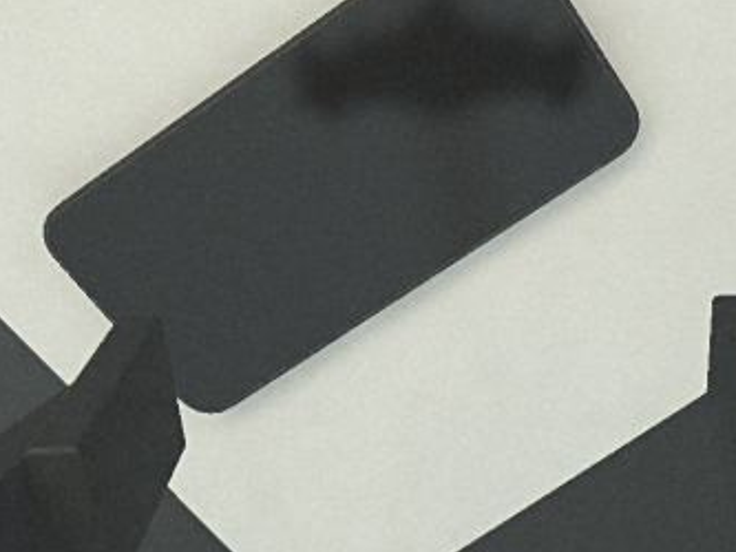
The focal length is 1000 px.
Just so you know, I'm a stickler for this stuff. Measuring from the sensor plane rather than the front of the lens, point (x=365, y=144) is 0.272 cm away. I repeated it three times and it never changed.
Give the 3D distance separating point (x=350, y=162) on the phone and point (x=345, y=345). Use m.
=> ~0.06 metres
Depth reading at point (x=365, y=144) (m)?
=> That 0.272 cm doesn't fit this picture. I'd estimate 0.272 metres.
